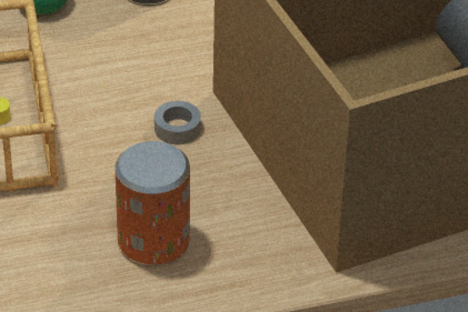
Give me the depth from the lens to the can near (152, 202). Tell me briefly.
Roughly 1.64m.
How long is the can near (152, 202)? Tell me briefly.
About 0.13m.
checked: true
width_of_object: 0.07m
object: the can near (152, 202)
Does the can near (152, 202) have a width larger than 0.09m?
no
